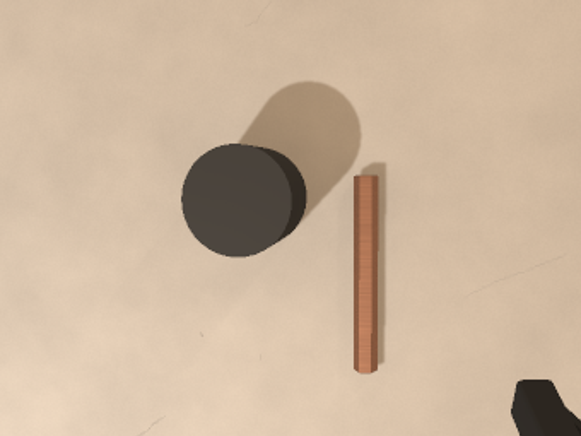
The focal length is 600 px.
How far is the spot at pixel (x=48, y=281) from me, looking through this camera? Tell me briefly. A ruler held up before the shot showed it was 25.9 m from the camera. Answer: Roughly 25.9cm. The 25.9 m figure must have the wrong number or unit.
